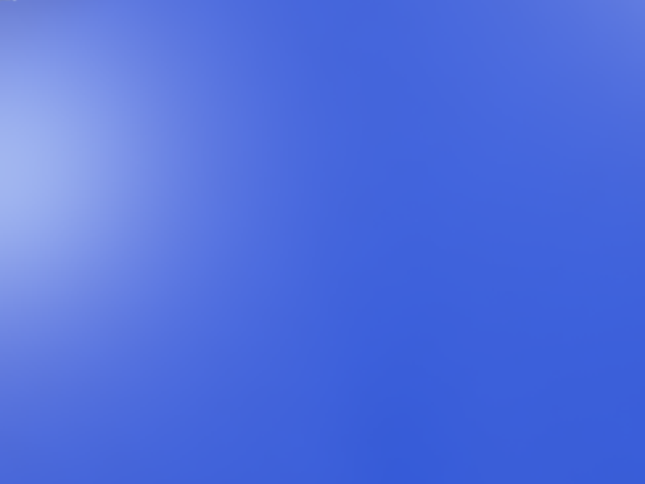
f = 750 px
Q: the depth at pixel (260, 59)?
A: 27 cm.
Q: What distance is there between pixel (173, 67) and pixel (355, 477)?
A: 19 cm.
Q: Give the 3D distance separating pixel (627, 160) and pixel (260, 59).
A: 14 cm.
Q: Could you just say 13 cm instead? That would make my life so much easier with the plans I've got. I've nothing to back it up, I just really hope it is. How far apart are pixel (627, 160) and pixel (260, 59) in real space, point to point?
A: 14 cm.
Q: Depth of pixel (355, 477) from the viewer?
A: 34 cm.
